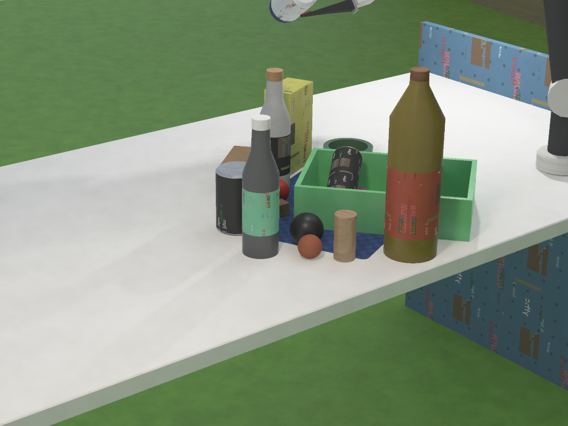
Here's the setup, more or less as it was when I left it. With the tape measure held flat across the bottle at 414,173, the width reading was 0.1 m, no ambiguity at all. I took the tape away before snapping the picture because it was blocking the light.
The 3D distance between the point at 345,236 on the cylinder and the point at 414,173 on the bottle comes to 0.17 m.
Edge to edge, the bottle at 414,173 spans 0.1 m.
